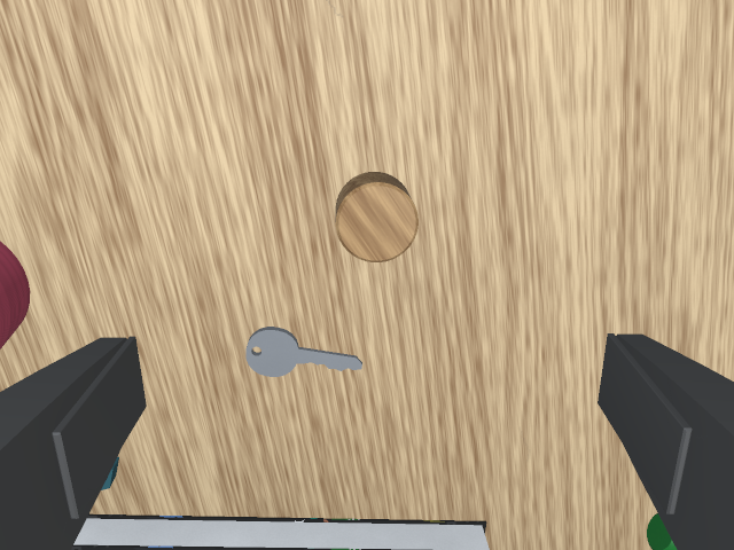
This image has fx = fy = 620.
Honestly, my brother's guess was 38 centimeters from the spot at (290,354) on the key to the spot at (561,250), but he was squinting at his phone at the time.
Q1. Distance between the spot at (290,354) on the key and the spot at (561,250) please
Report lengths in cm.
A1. 11.2

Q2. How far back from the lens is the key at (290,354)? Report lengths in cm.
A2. 24.5

